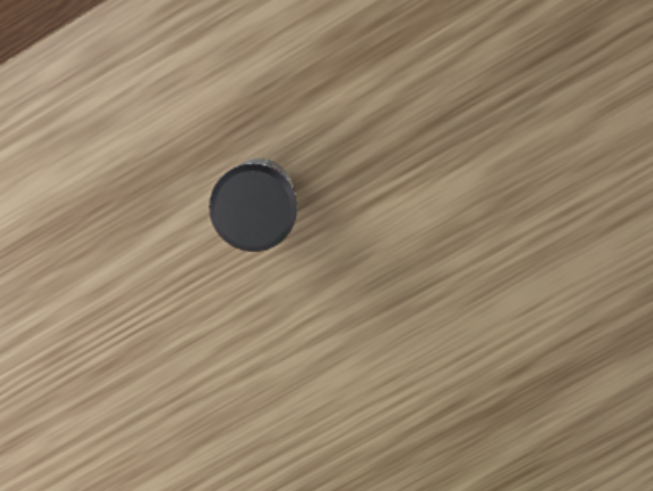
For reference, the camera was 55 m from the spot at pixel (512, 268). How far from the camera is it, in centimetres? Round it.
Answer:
55 m can't be right. It looks like about 55 cm.
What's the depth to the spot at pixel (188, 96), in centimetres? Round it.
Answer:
51 cm
